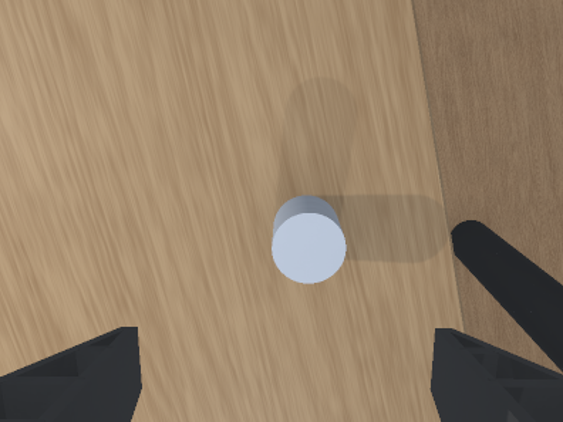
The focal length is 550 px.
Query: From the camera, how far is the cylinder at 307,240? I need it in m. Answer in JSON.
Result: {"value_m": 0.297}
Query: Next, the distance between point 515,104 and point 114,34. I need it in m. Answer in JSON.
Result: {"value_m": 1.004}
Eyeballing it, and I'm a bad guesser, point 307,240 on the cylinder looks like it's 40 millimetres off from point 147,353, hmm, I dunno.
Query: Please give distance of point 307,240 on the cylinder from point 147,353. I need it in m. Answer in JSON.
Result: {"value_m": 0.144}
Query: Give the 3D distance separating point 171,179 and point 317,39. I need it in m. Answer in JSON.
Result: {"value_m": 0.119}
